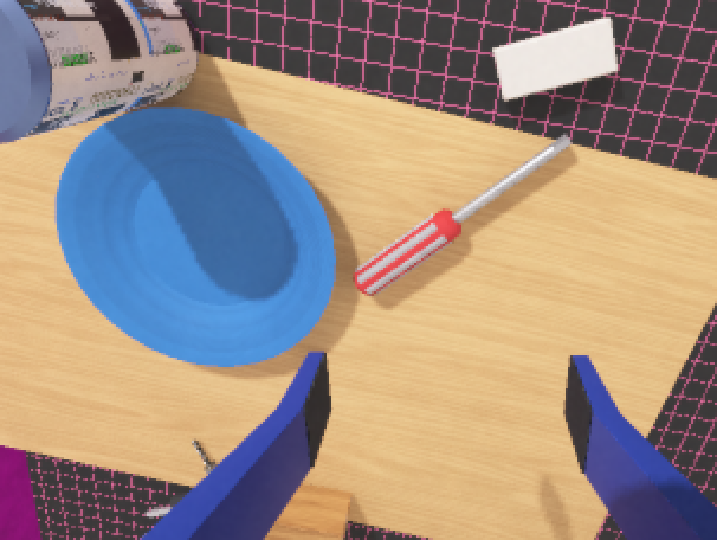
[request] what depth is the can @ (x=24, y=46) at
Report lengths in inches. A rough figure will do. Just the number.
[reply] 8
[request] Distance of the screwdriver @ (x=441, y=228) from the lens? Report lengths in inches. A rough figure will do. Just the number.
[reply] 12
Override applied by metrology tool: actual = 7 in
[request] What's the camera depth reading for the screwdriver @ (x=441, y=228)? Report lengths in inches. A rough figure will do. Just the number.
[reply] 7
